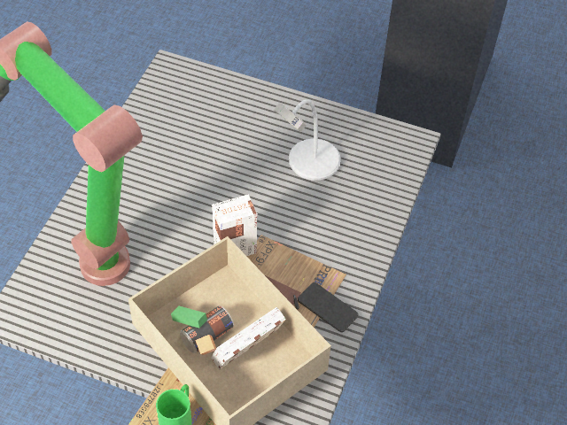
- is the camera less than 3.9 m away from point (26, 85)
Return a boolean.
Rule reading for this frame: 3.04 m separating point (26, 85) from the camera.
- true
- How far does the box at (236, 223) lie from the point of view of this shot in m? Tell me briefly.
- The camera is 1.86 m from the box at (236, 223).
